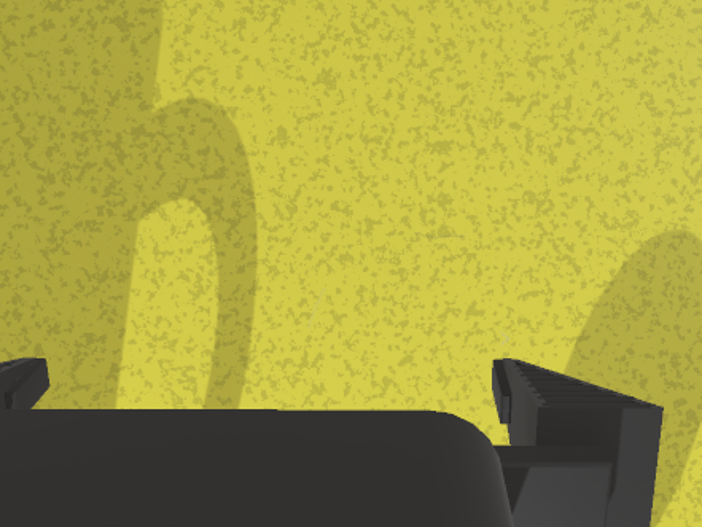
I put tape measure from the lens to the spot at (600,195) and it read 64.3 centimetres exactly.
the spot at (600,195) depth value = 64.3 centimetres
